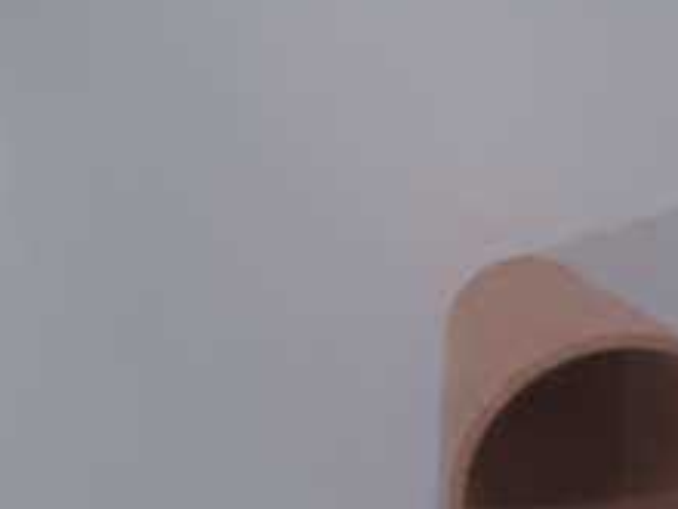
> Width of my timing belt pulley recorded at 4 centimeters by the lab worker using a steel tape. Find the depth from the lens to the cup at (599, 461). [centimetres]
About 27 centimeters.
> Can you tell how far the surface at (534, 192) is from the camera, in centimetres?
About 30 centimeters.
